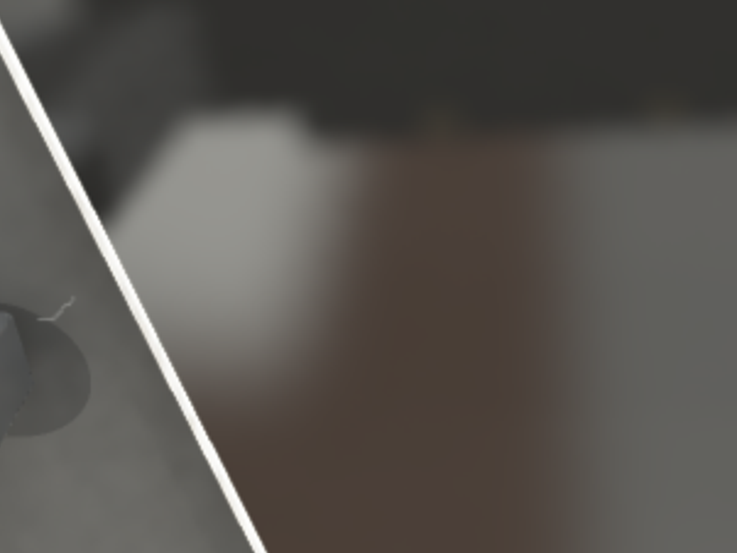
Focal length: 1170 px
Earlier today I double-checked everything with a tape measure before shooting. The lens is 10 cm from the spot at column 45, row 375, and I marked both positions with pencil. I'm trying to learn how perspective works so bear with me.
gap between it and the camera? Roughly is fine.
Based on your figure, 10 cm.
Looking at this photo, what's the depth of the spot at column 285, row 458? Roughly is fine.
9 cm.
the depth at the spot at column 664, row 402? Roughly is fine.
Depth: 9 cm.
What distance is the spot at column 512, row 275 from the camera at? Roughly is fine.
That's 8 cm.
